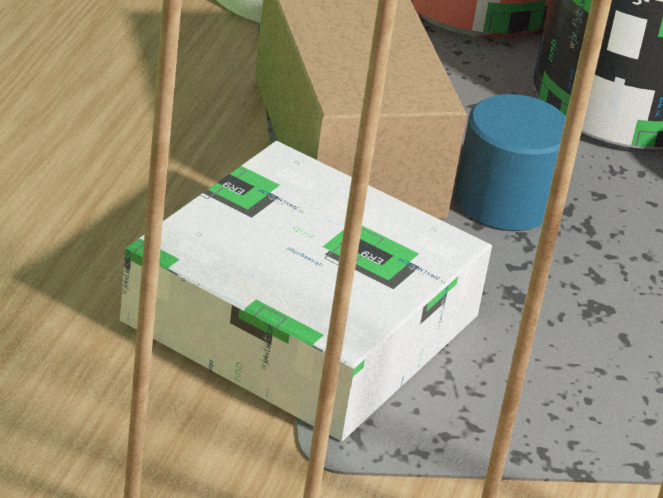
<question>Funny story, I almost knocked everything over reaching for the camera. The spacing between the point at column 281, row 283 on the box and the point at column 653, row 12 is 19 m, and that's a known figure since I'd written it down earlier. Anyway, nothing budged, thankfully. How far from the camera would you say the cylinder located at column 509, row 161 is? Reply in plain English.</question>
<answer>Estimated at 69.1 cm.</answer>
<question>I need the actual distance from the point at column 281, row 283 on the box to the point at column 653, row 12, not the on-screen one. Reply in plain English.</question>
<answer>About 18.8 cm, going by the photo. Is 19 m a typo?</answer>
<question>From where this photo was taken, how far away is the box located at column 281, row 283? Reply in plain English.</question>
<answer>Its depth is about 62.1 cm.</answer>
